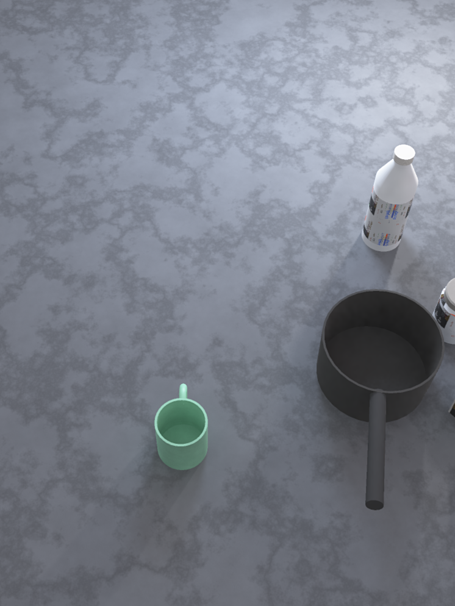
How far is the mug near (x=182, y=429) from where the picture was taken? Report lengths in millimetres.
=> 1137 millimetres.
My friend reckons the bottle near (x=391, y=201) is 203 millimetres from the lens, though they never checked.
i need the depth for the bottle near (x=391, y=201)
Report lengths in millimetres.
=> 1230 millimetres.
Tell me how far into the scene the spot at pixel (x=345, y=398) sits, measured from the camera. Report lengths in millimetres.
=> 1126 millimetres.
